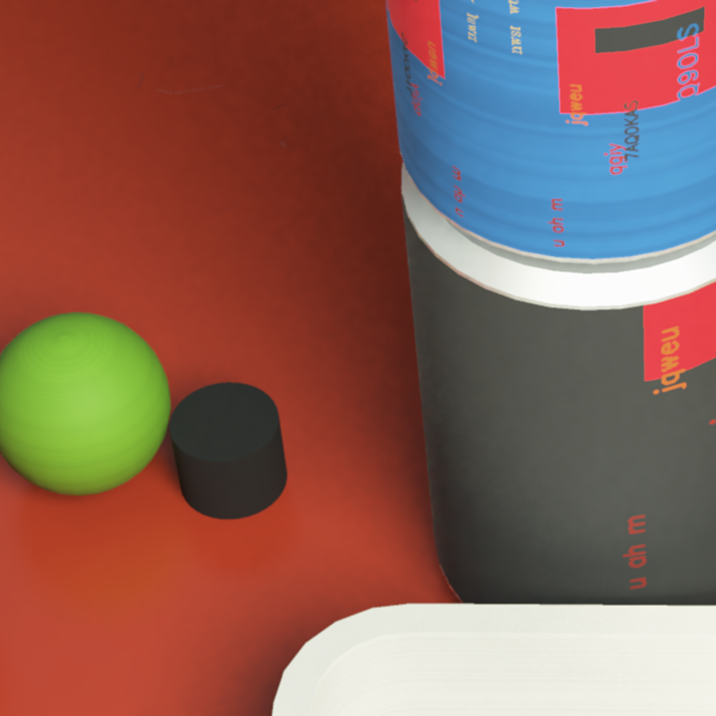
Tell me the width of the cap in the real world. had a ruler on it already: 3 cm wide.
The true width of the cap is 3 cm.

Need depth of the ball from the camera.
The depth of the ball is 78 cm.

